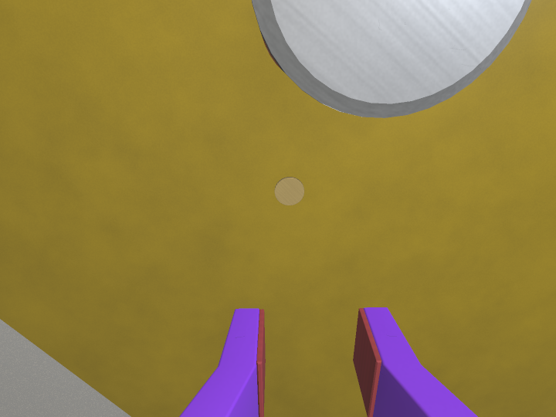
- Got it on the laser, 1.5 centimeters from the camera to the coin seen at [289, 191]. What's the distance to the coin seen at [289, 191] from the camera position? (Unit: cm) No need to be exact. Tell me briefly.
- About 22 centimeters, going by the photo. Is 1.5 centimeters a typo?
